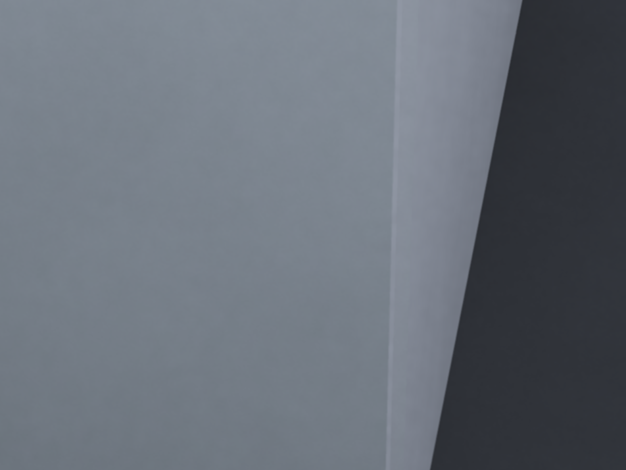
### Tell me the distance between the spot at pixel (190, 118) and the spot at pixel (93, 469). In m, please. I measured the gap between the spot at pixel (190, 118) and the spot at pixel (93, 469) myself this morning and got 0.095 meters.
0.095 meters.

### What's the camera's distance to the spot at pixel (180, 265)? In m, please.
0.348 meters.

